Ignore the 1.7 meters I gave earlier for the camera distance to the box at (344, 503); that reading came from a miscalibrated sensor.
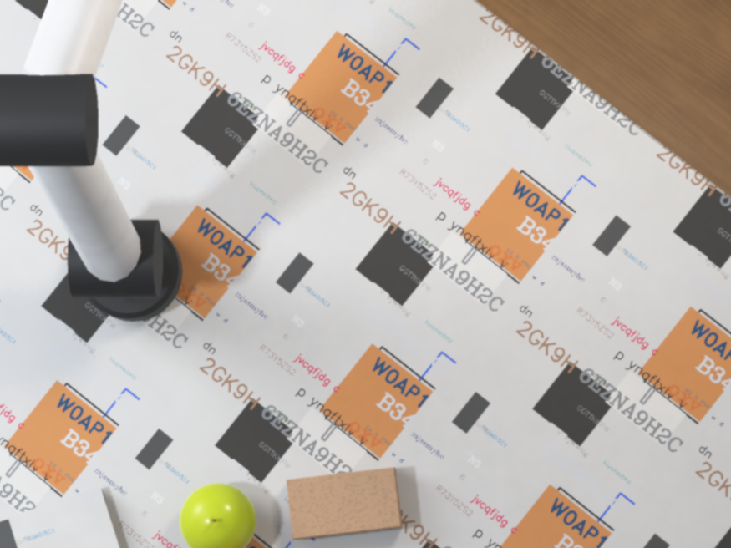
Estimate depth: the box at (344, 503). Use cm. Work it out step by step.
Actual size: about 4.7 cm
Edge pixels: (340, 474), (347, 532)
Size in the image = sqrt((347 - 340)^2 + (532 - 474)^2) = 58 px
Focal length: about 2880 px
Distance from the camera = focal length * actual size / size in the image = 2880 * 4.7 / 58 = 233.4 cm
